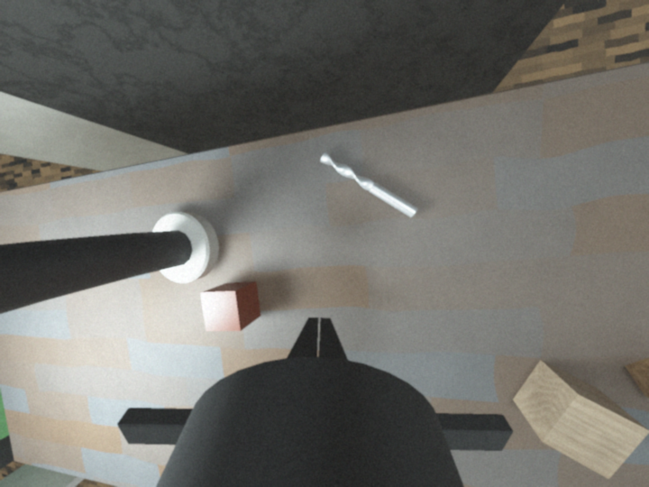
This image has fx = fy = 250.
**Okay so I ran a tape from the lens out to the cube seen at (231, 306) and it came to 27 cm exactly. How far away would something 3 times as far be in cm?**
81 cm

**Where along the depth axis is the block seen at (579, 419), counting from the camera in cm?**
about 19.3 cm

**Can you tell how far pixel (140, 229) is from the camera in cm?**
about 35 cm

